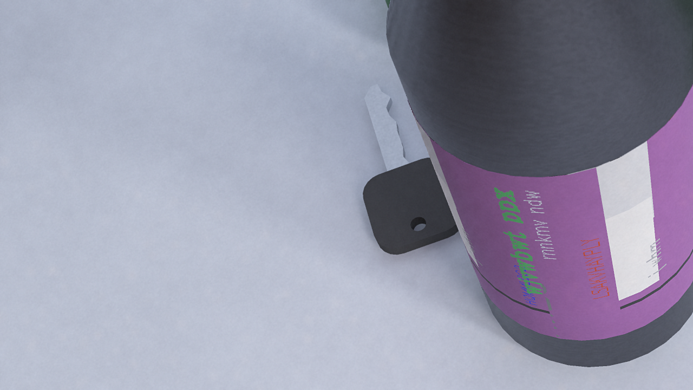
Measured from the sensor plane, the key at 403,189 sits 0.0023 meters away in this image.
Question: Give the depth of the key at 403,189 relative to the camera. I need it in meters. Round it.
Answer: I think there's been a mix-up: it looks like 0.28 meters, not 0.0023 meters.

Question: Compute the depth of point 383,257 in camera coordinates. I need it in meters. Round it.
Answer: 0.28 meters

